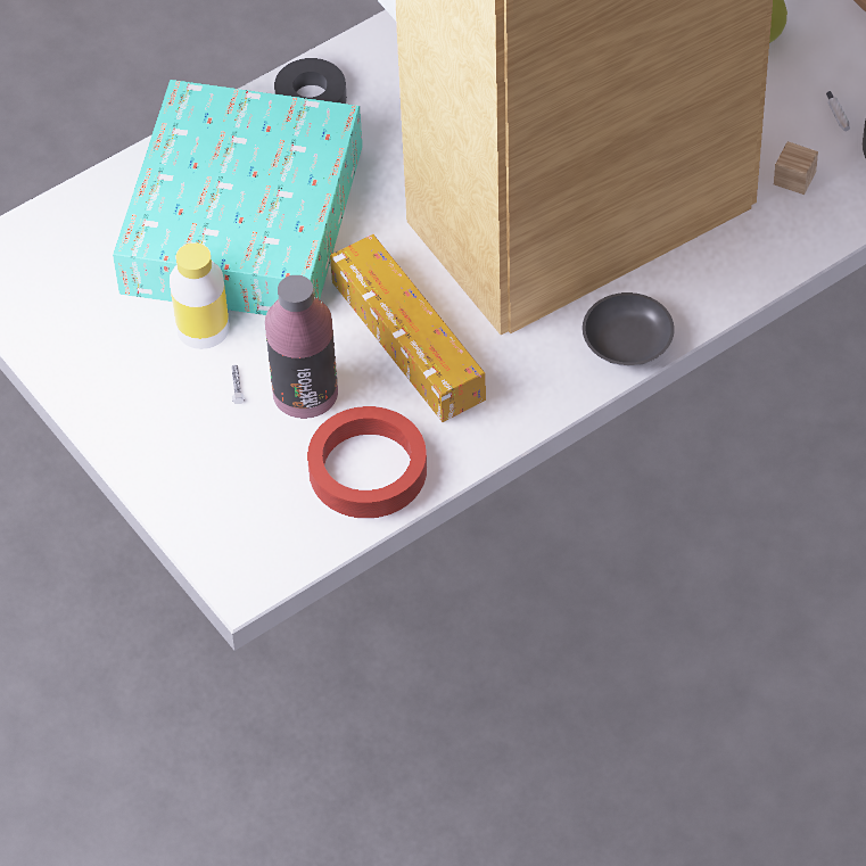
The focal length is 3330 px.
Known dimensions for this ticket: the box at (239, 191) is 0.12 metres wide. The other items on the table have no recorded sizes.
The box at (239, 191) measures 0.12 metres across.
